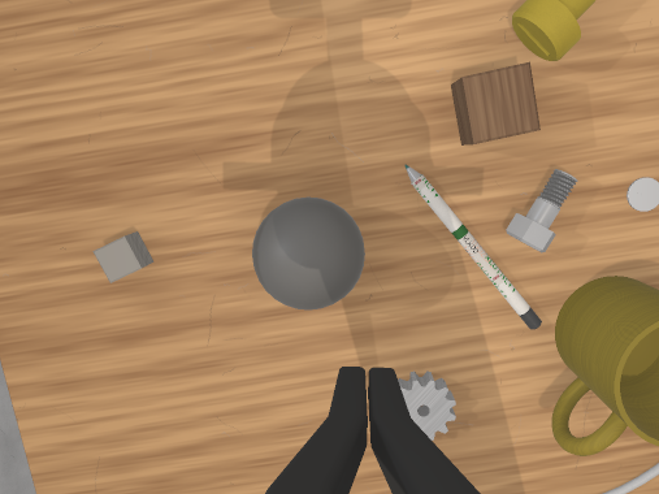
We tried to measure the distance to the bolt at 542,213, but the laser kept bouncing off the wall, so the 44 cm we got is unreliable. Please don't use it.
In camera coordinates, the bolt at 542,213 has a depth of 32 cm.
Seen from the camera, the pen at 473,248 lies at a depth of 34 cm.
